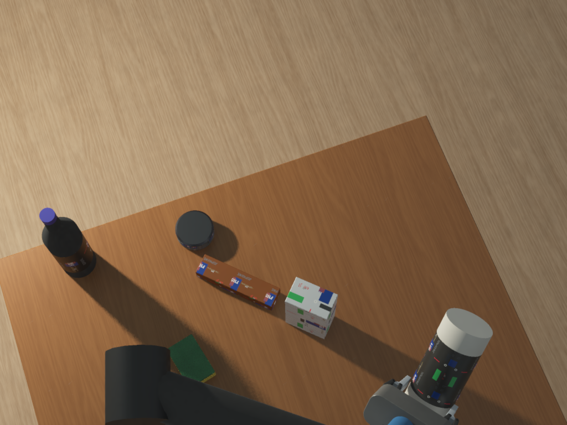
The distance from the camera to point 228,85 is 336 centimetres.
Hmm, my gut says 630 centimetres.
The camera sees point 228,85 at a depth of 336 centimetres.
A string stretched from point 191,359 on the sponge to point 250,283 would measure 21 centimetres.
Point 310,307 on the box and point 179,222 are 39 centimetres apart.
